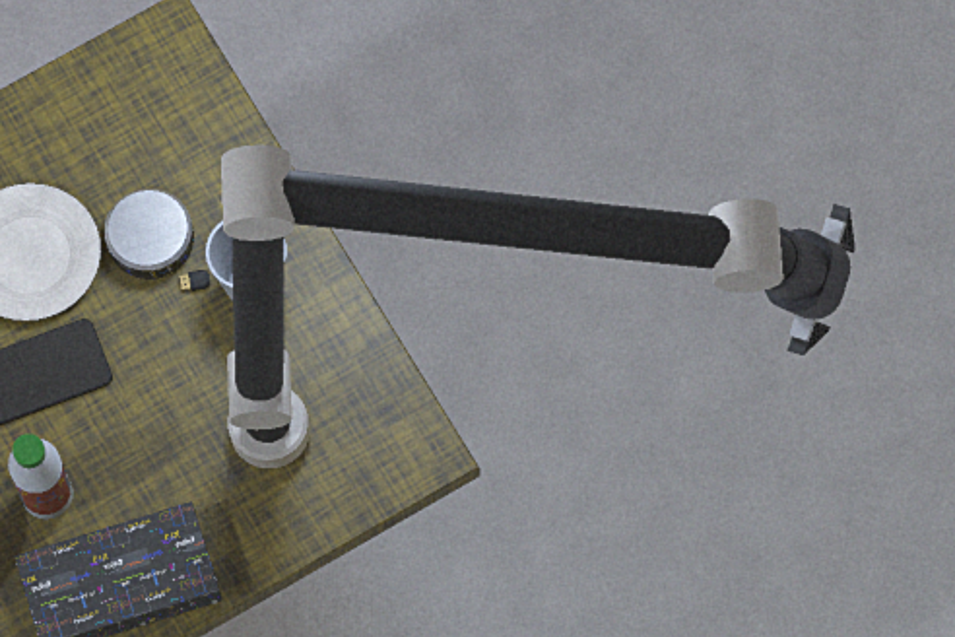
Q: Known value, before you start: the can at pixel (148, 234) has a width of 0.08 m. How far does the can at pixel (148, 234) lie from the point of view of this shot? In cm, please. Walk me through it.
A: Physical span = 8.0 cm (from the question)
Edge pixels: (105, 234), (193, 234)
Apparent span = 193 - 105 = 88 px
Focal length: about 4680 px
Distance from the camera = focal length * physical span / apparent span = 4680 * 8.0 / 88 = 425.5 cm
